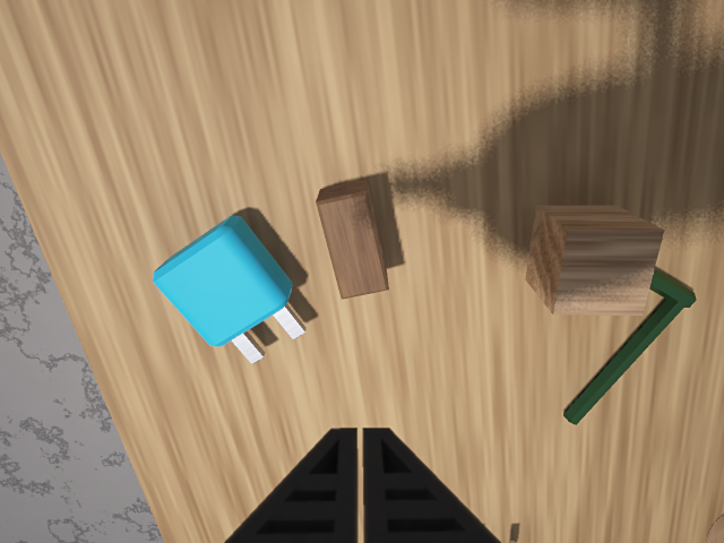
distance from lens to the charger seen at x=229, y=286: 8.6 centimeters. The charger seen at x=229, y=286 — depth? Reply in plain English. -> The z-distance from the camera to the charger seen at x=229, y=286 is 8.6 centimeters.
